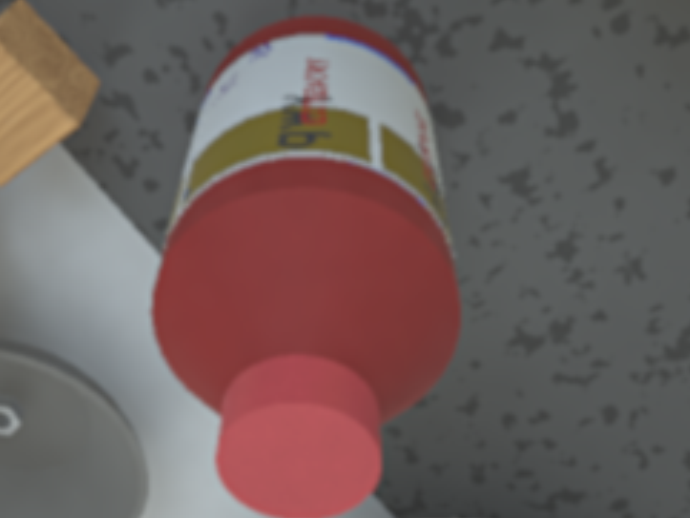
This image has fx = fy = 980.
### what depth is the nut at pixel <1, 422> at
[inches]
13.7 inches

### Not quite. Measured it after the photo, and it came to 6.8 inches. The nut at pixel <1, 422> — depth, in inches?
6.8 inches

